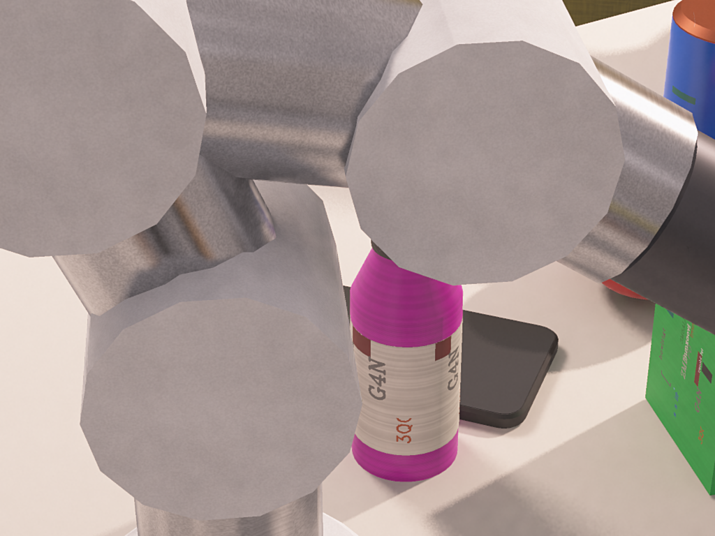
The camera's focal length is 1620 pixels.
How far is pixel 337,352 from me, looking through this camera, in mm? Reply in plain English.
Depth: 491 mm.
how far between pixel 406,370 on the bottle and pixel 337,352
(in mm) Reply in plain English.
Roughly 186 mm in a straight line.
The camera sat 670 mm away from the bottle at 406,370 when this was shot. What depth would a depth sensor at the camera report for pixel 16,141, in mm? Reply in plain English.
That's 440 mm.
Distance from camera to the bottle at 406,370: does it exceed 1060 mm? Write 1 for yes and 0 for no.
0
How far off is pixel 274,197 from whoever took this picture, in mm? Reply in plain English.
The depth is 534 mm.
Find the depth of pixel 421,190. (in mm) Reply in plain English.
It's 498 mm away.
